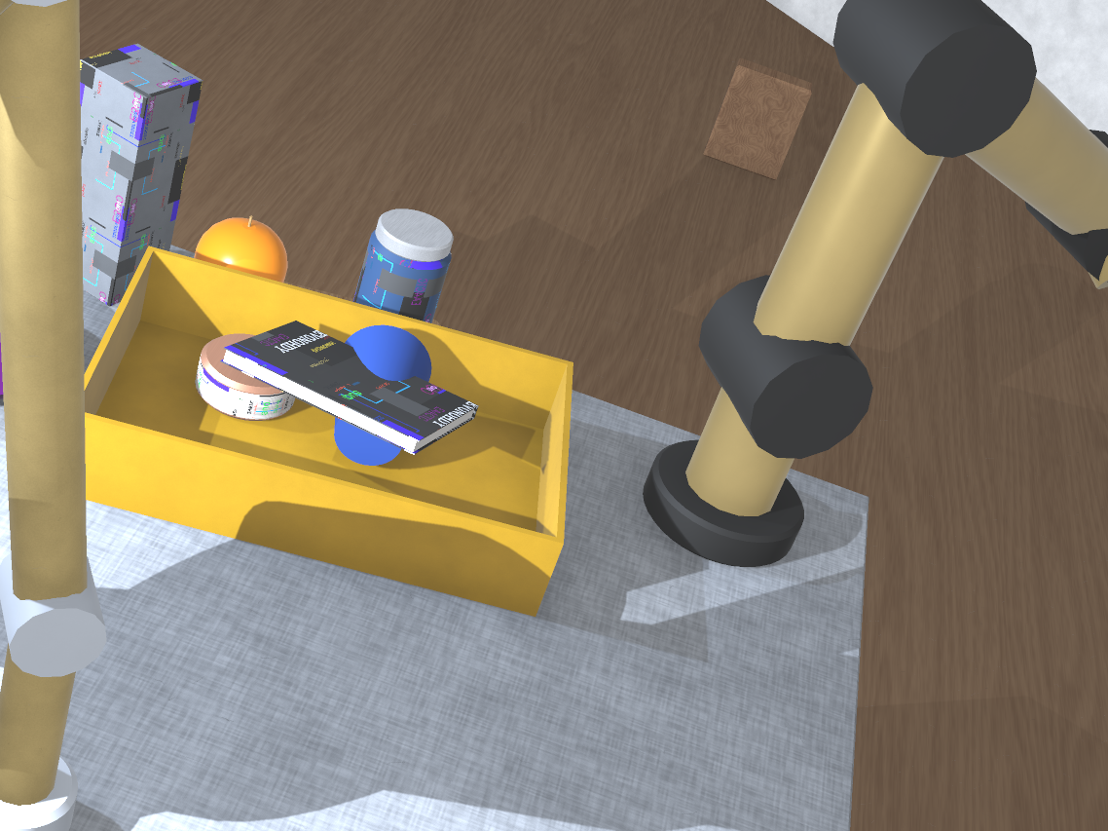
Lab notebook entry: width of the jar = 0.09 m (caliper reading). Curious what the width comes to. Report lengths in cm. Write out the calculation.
True size = 9.0 cm (given)
There's nothing to calculate: the width is 9.0 cm.
